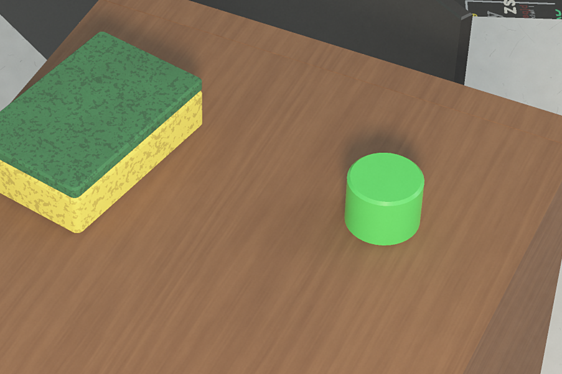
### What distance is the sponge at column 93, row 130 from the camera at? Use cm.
79 cm from the camera.

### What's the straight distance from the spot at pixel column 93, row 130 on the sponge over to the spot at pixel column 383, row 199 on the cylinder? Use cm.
Around 12.5 cm, point to point.

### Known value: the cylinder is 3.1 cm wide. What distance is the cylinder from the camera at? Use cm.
That's 77.5 cm.

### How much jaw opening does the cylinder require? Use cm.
3.1 cm

